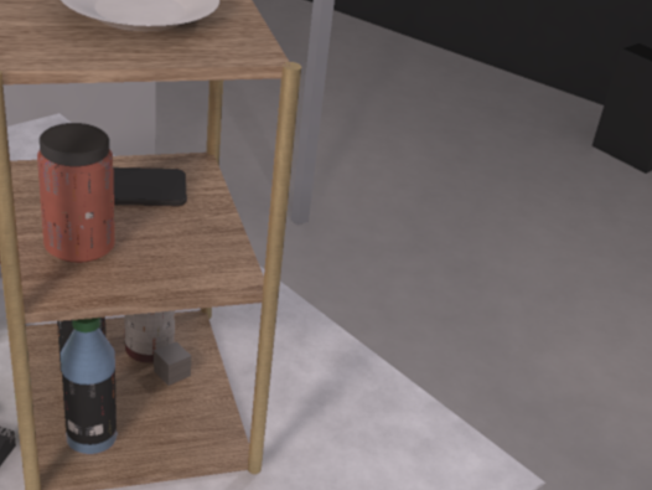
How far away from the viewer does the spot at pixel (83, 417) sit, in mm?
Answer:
Approximately 1159 mm.
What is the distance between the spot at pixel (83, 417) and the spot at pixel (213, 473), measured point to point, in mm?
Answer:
About 170 mm apart.
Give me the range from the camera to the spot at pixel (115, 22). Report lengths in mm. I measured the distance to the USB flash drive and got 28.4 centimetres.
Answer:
I'd say 921 mm.
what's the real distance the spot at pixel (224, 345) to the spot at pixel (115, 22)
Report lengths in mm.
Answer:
Approximately 595 mm.
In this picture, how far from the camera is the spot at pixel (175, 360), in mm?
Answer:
It's about 1298 mm away.
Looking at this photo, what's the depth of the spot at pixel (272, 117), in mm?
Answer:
Around 3809 mm.
